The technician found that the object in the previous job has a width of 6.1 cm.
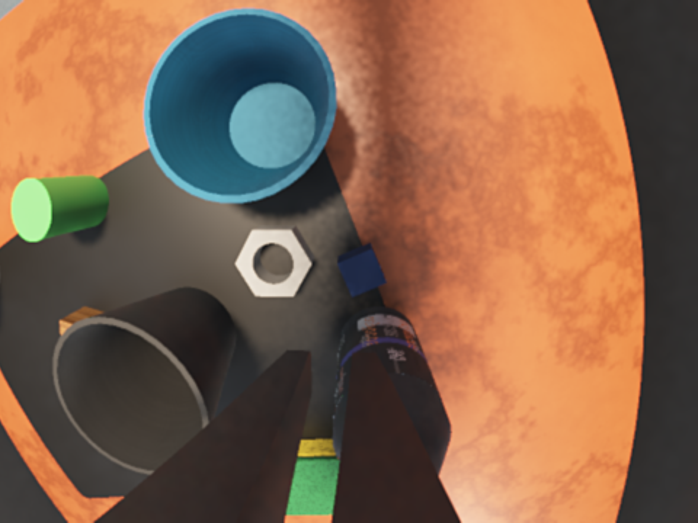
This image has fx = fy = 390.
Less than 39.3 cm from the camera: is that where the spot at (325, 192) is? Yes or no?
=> yes
